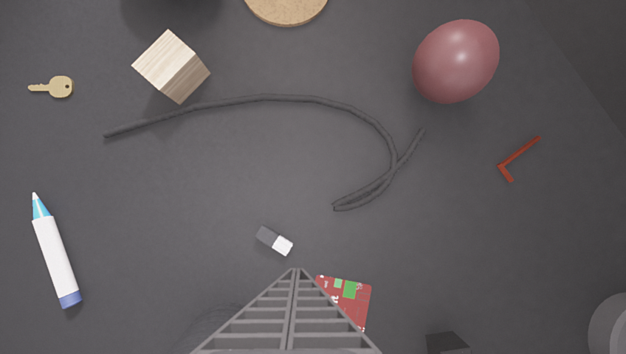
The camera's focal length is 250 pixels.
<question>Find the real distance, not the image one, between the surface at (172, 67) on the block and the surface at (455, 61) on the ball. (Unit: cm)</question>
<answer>22.7 centimetres</answer>
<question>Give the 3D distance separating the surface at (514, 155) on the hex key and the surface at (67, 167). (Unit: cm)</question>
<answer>43 centimetres</answer>
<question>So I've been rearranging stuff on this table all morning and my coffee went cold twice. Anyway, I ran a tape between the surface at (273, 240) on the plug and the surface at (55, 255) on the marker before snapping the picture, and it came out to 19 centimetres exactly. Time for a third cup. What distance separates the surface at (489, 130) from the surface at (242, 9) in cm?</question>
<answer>28.1 centimetres</answer>
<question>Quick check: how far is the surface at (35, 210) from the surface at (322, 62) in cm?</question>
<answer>29.6 centimetres</answer>
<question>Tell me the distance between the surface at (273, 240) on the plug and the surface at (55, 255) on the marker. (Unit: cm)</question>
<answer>19 centimetres</answer>
